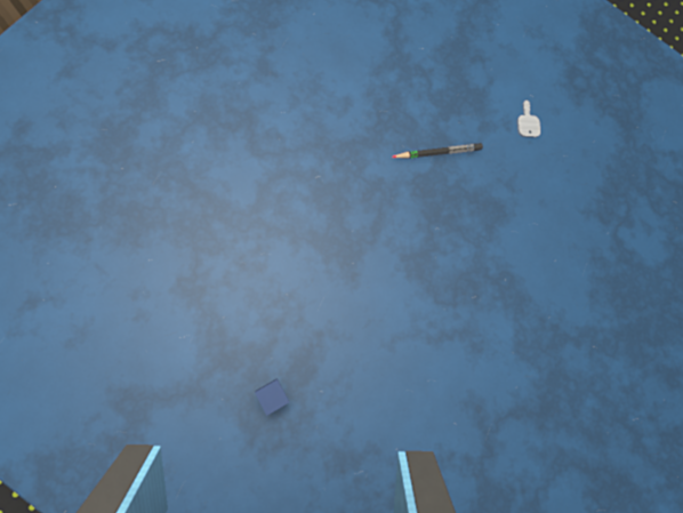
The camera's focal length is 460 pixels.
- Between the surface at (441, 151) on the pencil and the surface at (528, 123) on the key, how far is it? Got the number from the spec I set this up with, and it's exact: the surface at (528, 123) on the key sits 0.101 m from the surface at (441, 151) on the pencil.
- 0.101 m
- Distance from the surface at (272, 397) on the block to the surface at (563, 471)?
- 0.26 m
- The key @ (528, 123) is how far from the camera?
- 0.464 m
